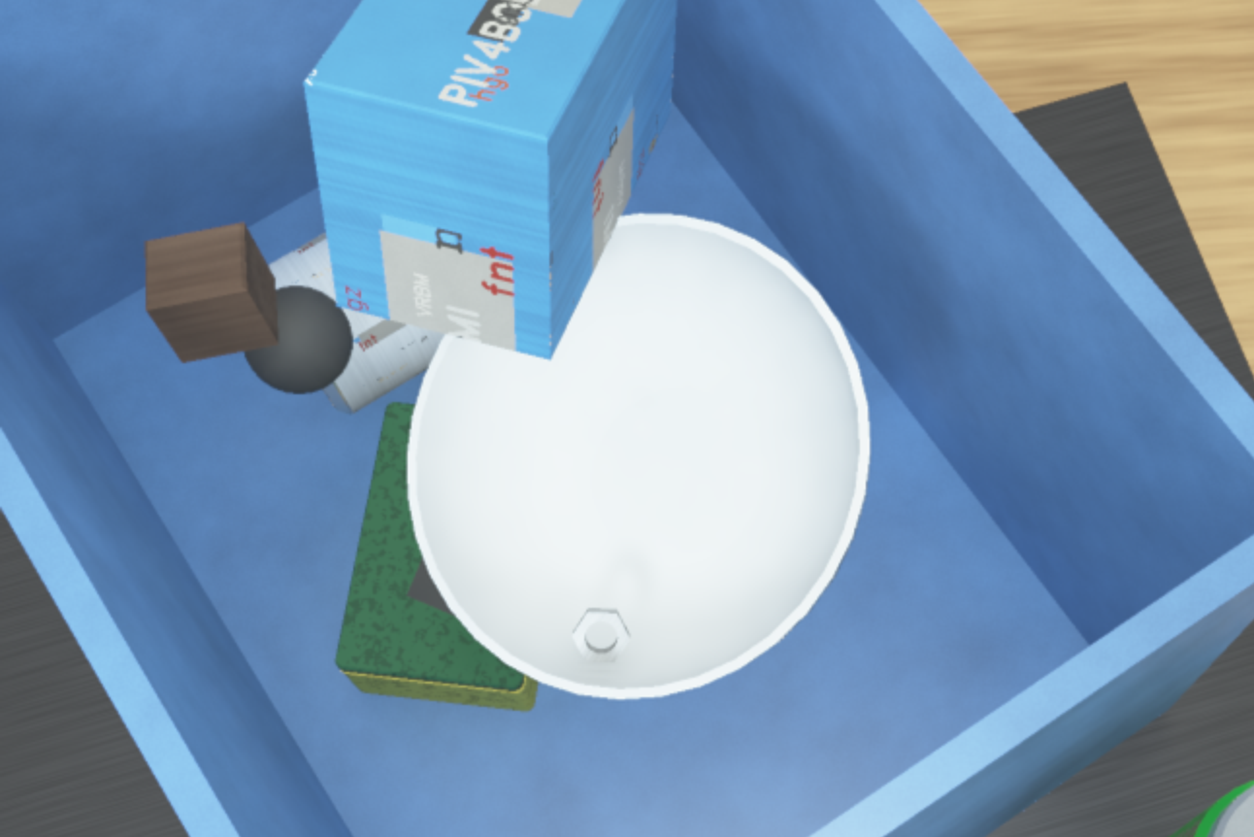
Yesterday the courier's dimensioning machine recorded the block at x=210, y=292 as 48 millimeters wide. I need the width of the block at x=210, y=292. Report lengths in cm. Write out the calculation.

Real size = 4.8 cm (given)
No estimate is needed, so the answer is 4.8 cm.
